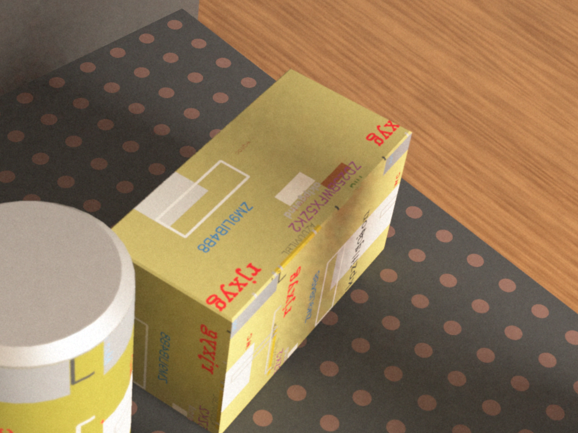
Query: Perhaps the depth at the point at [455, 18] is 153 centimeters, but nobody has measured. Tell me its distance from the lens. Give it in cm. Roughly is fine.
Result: 189 centimeters
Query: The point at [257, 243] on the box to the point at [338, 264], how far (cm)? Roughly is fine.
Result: 6 centimeters
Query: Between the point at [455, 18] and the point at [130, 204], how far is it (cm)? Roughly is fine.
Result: 138 centimeters
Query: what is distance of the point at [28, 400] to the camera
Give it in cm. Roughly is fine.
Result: 38 centimeters
